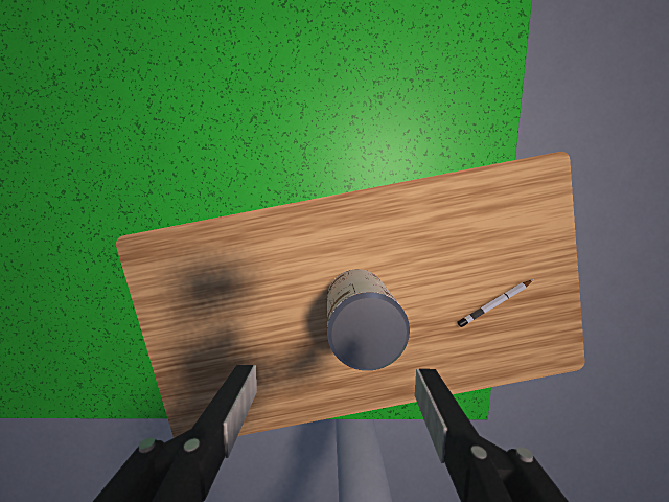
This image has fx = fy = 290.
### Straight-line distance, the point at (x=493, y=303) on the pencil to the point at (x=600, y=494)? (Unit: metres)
around 1.52 m

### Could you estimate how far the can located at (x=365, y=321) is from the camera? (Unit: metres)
around 0.26 m

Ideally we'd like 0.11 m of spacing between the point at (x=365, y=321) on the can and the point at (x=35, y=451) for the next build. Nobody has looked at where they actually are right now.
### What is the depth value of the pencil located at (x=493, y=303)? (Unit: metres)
around 0.37 m

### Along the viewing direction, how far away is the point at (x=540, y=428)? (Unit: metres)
around 1.15 m

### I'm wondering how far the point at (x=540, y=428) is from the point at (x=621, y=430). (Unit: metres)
around 0.32 m

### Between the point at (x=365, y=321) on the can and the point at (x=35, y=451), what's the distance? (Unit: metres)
around 1.58 m

